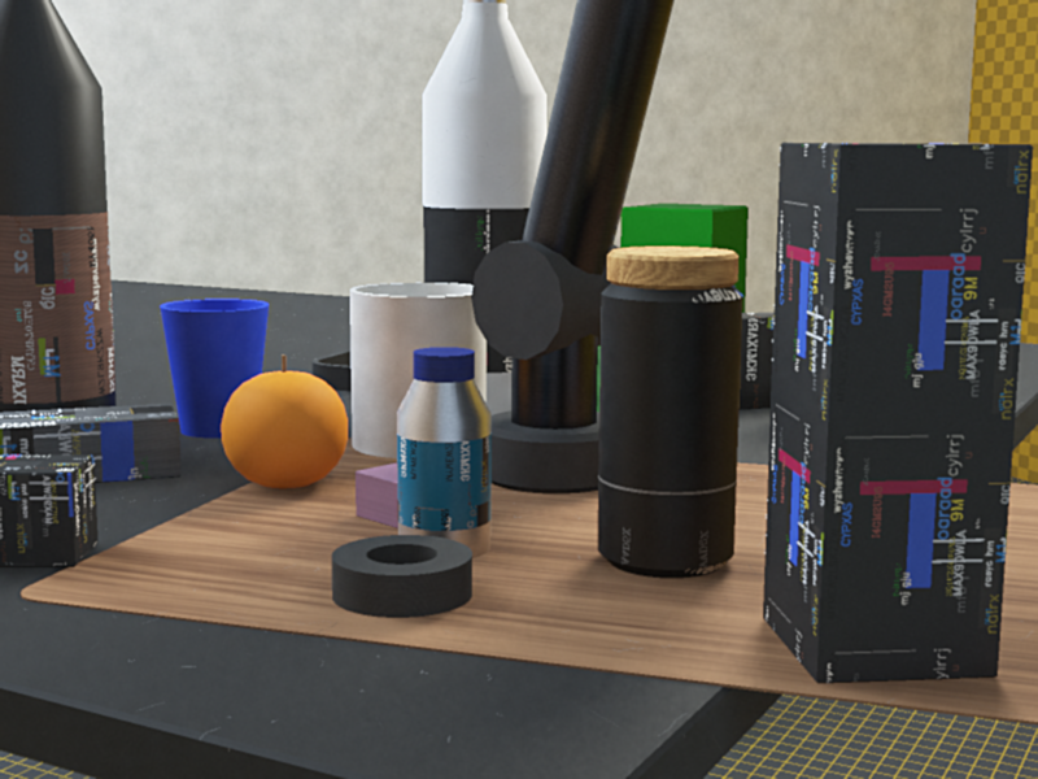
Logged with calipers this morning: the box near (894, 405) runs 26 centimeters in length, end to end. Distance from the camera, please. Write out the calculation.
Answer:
Physical span ~ 26.0 cm, as given
Endpoints: (886, 680), (906, 143)
Apparent span = sqrt((906 - 886)**2 + (680 - 143)**2) = 537 px
Focal length ~ 1430 px
Distance = focal length * physical span / apparent span = 1430 * 26.0 / 537 = 69.2 cm
